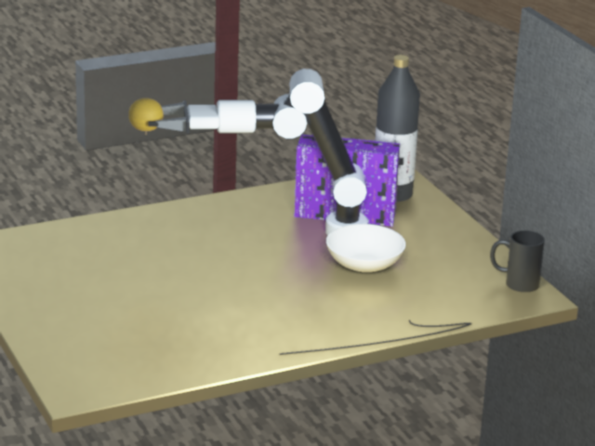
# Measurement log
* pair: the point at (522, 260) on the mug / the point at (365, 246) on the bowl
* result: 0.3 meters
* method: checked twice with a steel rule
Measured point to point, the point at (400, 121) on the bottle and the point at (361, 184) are 0.19 meters apart.
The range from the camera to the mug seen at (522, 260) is 3.08 meters.
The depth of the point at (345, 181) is 3.2 meters.
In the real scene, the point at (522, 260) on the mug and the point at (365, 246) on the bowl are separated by 0.3 meters, point to point.
